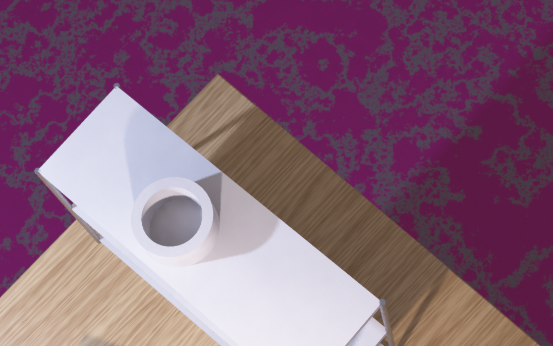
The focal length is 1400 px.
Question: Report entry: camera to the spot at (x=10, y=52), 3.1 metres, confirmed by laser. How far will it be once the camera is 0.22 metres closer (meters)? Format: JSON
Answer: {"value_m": 2.88}

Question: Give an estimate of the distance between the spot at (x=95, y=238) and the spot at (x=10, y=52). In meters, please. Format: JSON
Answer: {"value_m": 1.23}

